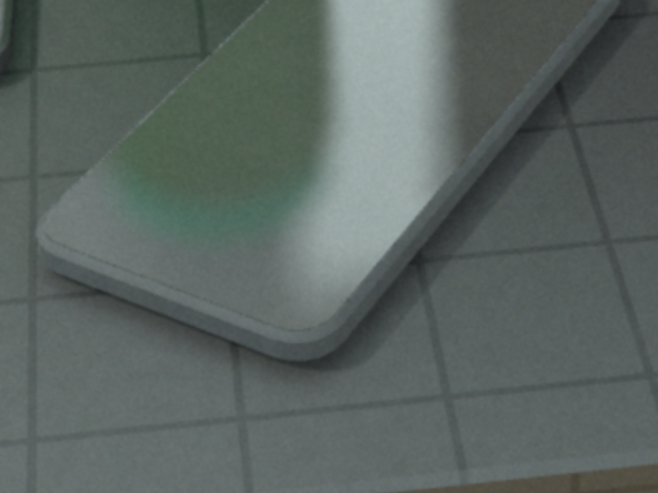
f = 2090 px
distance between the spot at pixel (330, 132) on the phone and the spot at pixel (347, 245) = 3.9 cm
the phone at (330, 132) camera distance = 46.8 cm
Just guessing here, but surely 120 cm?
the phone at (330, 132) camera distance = 46.8 cm
